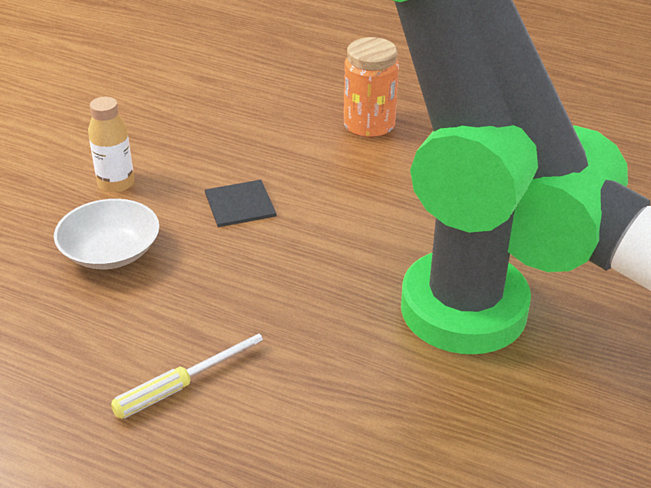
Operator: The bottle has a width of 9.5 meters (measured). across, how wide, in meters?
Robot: It looks closer to 0.043 meters, so I'd double-check that 9.5 meters.
